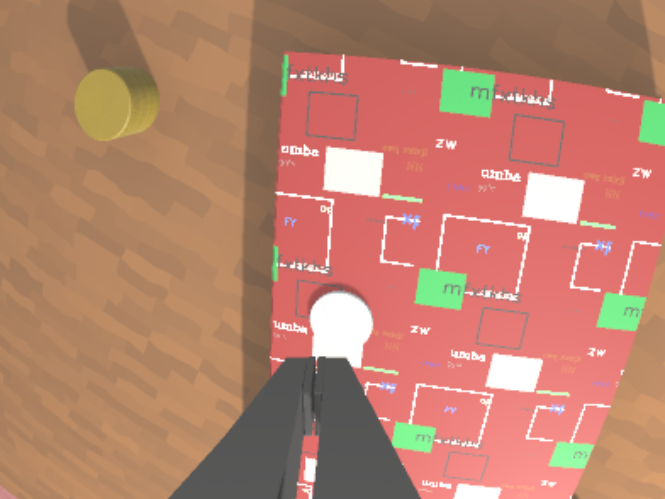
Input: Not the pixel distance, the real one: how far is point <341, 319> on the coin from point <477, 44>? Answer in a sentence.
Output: The segment joining point <341, 319> on the coin and point <477, 44> has a length of 11.6 cm.
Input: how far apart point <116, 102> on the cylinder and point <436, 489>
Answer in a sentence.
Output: In the real scene, point <116, 102> on the cylinder and point <436, 489> are separated by 21.8 cm, point to point.
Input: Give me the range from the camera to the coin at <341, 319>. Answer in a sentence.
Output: Measured from the camera, the coin at <341, 319> is 19.9 cm away.
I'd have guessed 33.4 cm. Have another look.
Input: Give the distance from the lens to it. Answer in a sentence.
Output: The distance from the camera to the coin at <341, 319> is 19.9 cm.
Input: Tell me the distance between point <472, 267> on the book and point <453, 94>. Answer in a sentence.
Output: The 3D distance between point <472, 267> on the book and point <453, 94> comes to 6.1 cm.
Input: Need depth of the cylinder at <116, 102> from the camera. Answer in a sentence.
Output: Seen from the camera, the cylinder at <116, 102> lies at a depth of 19.5 cm.
